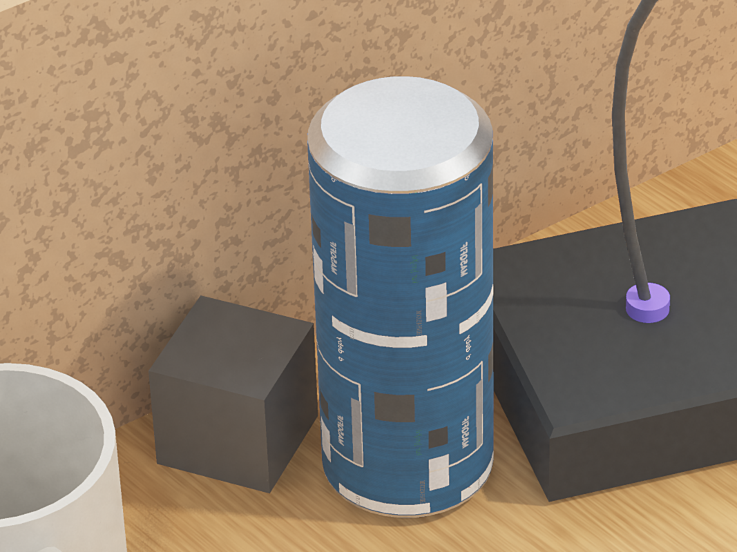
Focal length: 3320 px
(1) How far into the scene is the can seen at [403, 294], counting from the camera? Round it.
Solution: approximately 95 cm
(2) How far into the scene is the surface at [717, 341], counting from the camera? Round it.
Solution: approximately 103 cm
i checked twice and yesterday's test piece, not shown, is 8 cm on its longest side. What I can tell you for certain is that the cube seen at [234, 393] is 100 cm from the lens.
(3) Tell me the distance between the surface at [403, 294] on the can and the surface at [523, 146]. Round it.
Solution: approximately 15 cm
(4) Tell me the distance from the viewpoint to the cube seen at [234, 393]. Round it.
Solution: 100 cm
